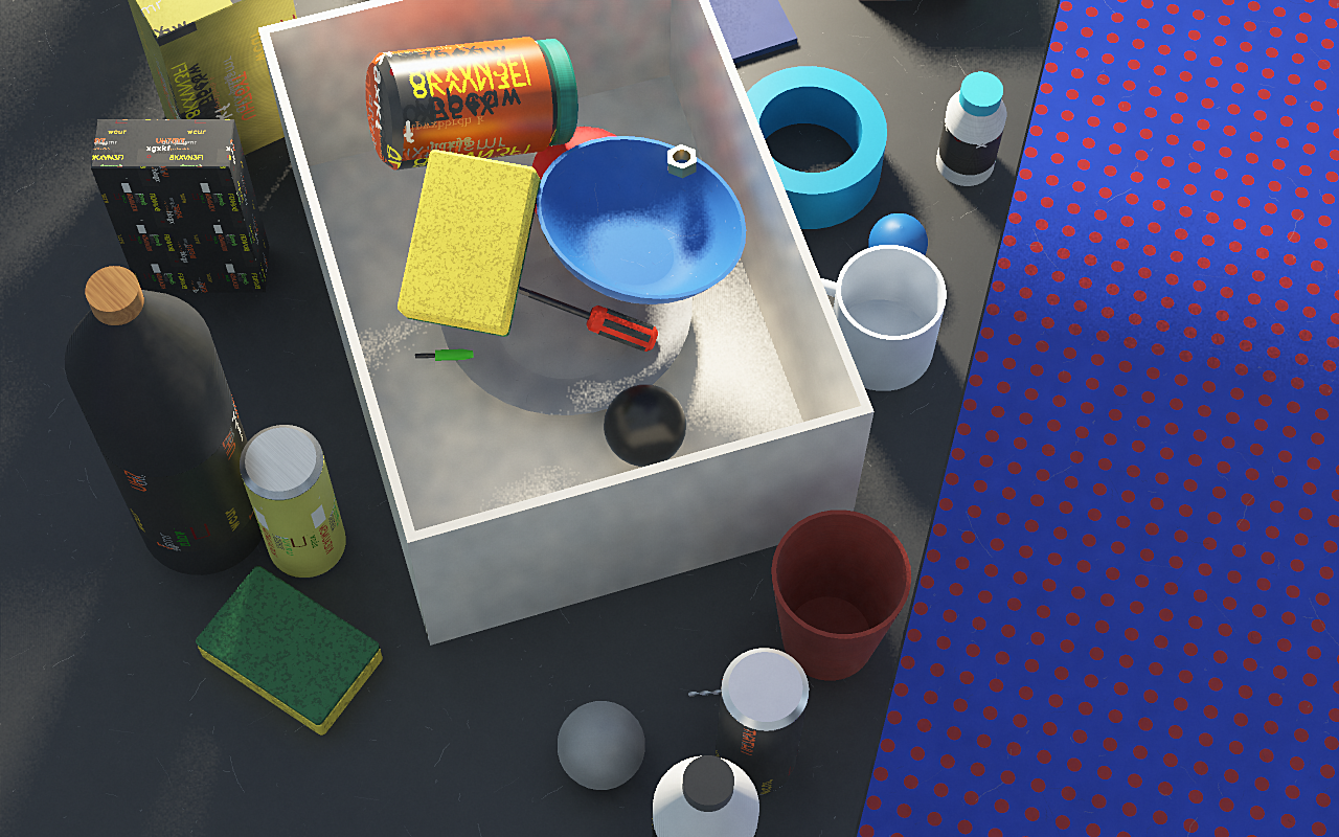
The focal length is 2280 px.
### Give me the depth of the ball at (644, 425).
I'd estimate 5 ft.

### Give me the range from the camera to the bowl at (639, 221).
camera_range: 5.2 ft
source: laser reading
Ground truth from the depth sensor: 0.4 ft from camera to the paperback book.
5.2 ft.

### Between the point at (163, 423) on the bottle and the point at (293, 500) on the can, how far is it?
Straight line: 0.4 ft.

